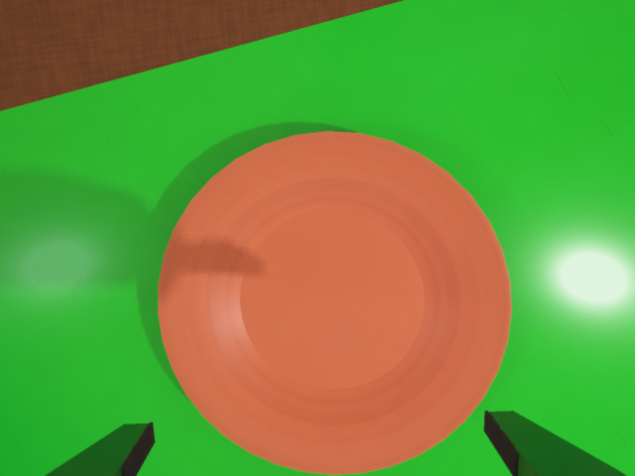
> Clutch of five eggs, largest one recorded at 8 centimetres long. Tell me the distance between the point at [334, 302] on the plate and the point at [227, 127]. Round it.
about 11 centimetres
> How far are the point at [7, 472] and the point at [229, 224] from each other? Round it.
about 21 centimetres
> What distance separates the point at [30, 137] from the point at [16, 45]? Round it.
about 5 centimetres
